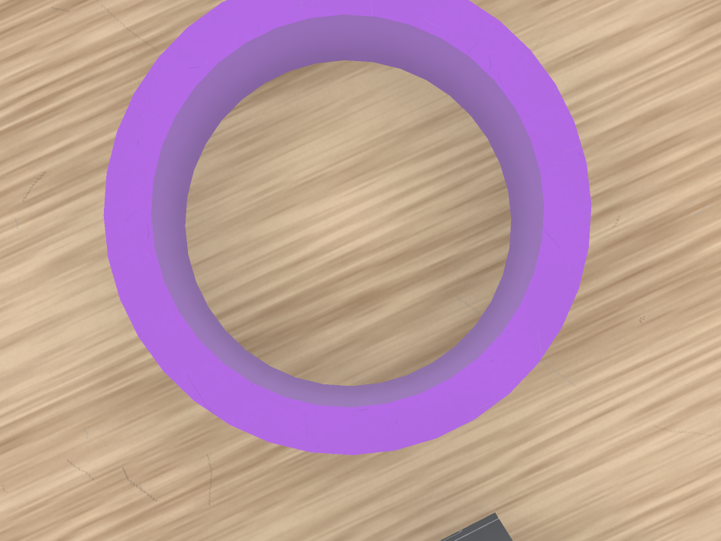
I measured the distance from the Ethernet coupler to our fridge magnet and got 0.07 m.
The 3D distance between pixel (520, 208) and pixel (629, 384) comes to 0.05 m.
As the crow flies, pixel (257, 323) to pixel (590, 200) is 0.09 m.
